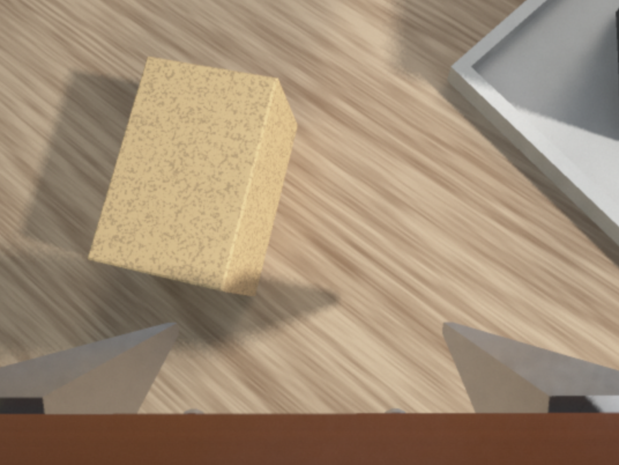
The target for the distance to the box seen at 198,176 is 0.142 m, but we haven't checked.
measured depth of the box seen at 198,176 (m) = 0.17
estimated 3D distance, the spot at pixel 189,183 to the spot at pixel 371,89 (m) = 0.096
